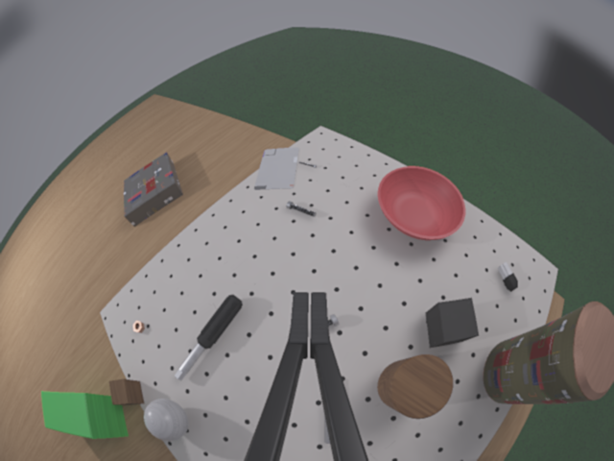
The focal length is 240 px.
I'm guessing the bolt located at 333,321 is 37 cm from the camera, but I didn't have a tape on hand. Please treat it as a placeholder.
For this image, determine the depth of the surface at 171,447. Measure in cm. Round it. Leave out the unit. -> 15
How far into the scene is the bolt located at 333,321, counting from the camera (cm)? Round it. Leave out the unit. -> 20
